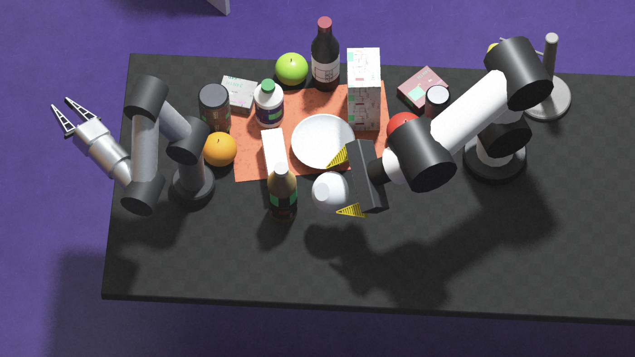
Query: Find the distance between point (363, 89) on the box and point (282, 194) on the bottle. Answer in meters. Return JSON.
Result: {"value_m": 0.29}
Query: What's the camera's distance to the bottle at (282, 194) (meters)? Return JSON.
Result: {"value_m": 4.85}
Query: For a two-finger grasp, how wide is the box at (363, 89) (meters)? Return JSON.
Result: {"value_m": 0.07}
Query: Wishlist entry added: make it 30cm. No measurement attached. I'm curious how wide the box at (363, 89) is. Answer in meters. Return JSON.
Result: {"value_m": 0.07}
